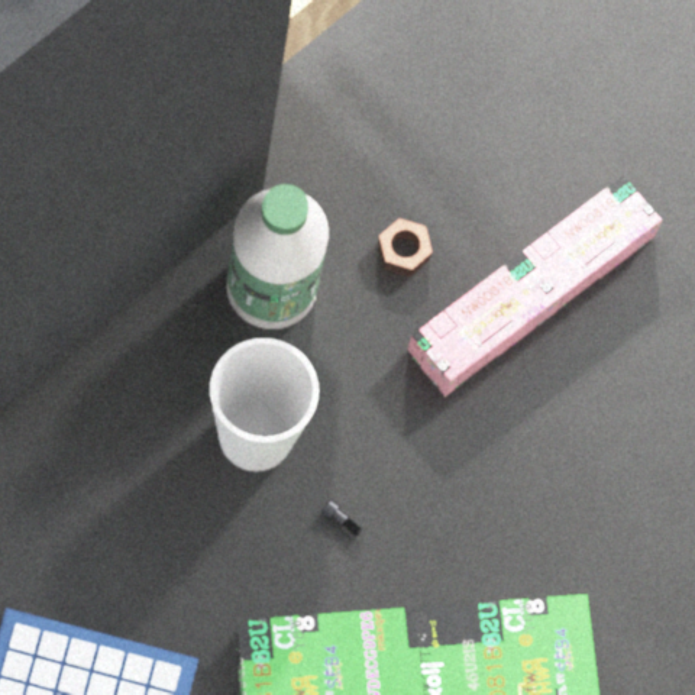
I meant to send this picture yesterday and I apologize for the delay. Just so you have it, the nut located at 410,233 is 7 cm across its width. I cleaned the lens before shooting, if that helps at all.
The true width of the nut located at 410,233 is 7 cm.
